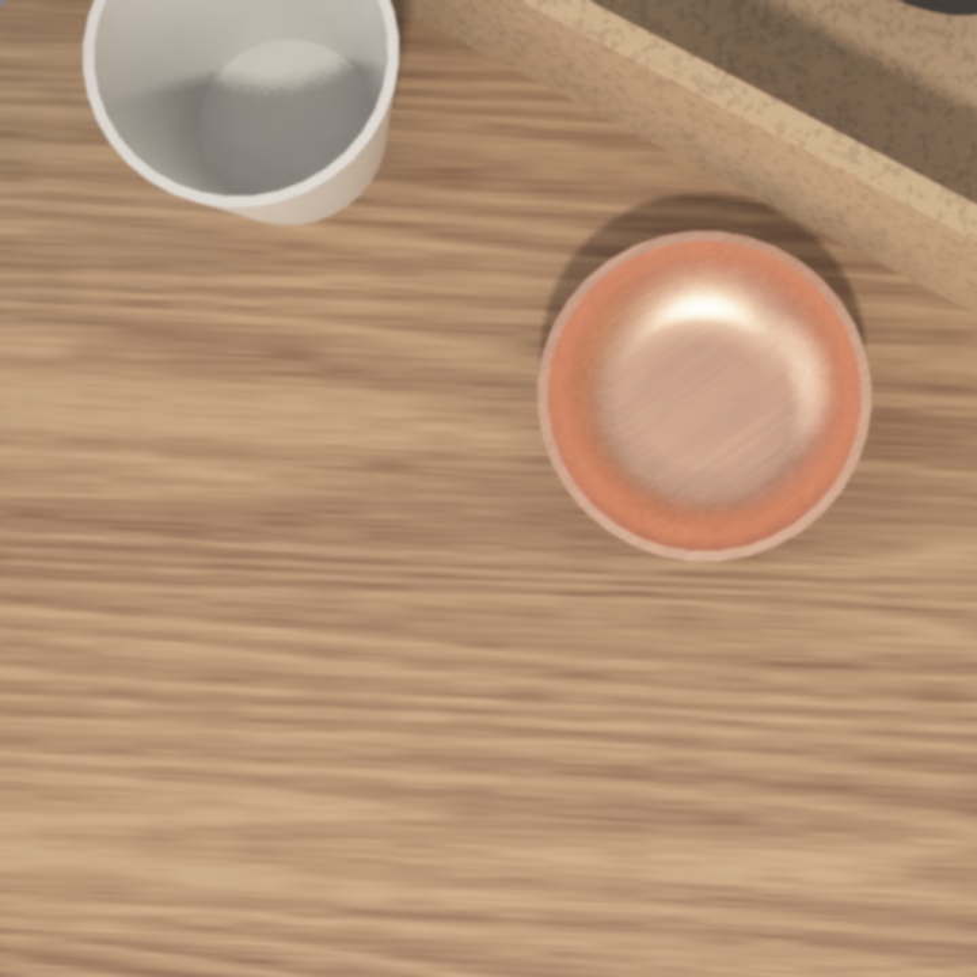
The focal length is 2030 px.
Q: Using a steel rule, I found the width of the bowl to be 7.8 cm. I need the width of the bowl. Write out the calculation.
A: Actual span ≈ 7.8 cm, as given
Answer: 7.8 cm
